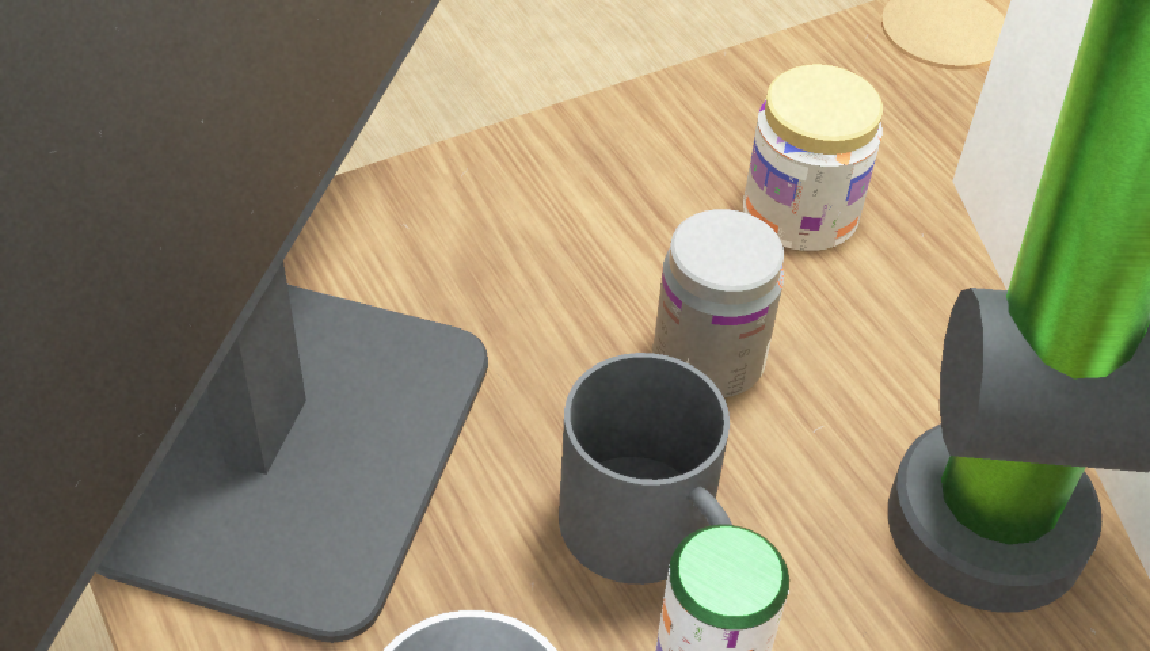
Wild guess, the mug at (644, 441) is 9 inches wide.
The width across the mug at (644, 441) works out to 3 inches.
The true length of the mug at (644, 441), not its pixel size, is 5 inches.
